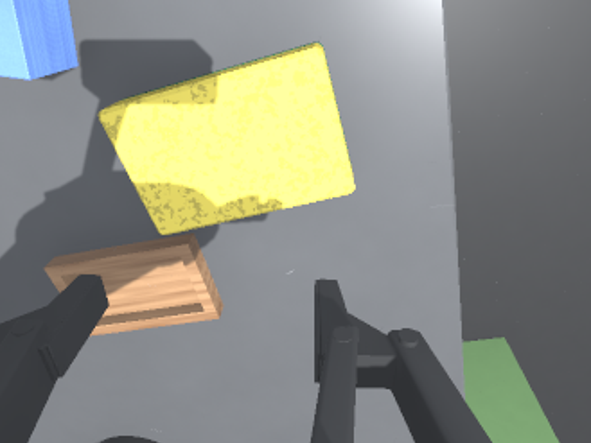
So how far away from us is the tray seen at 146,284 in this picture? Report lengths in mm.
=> 277mm
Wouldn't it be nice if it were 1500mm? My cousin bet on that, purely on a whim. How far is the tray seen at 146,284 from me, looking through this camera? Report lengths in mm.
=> 277mm
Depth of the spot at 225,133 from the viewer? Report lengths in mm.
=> 193mm
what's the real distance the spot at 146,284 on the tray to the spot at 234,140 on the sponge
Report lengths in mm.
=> 138mm
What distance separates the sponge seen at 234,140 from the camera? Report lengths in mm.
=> 194mm
